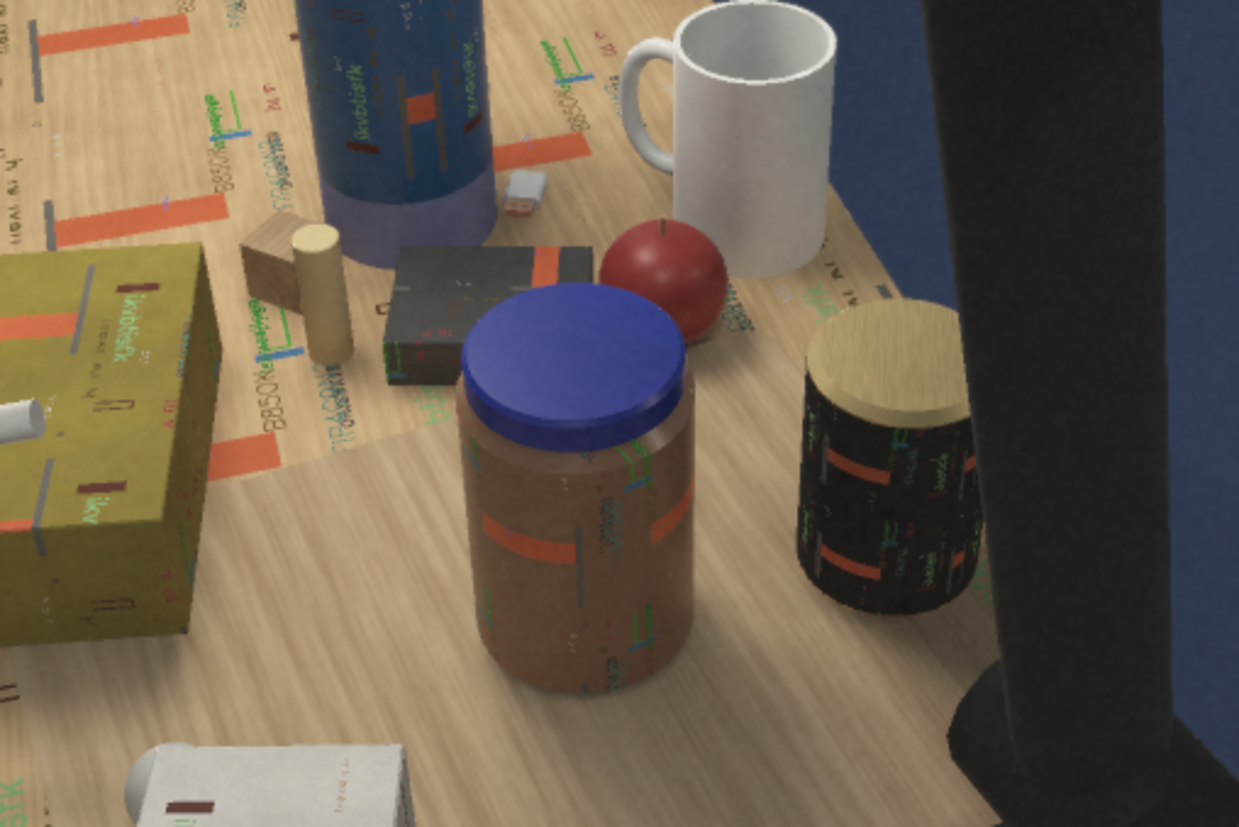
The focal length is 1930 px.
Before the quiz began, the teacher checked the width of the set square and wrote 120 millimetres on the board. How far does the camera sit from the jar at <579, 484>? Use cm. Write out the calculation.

Actual size ≈ 8.3 cm
Edge pixels: (464, 487), (693, 487)
Size in the image = 693 - 464 = 229 px
Distance = focal length · actual size / size in the image = 1930 · 8.3 / 229 = 70.0 cm
